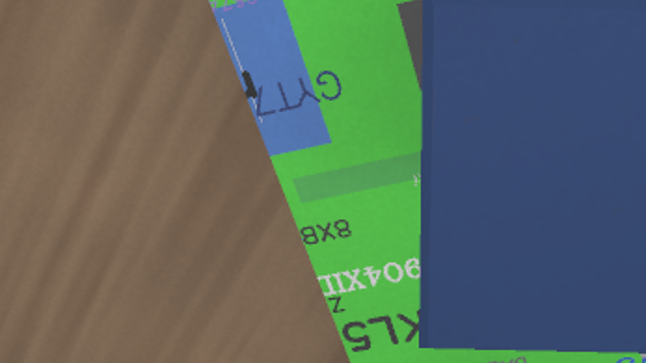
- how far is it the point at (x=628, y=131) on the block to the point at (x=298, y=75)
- 5.2 centimetres.
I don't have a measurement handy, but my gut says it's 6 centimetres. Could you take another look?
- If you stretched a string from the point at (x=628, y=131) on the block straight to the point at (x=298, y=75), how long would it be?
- 5.2 centimetres.
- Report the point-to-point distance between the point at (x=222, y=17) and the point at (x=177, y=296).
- 7.8 centimetres.
